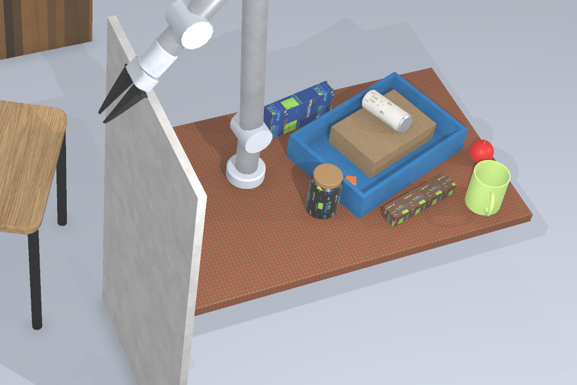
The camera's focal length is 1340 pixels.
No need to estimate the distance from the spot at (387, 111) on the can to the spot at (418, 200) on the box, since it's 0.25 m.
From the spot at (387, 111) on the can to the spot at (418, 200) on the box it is 0.25 m.
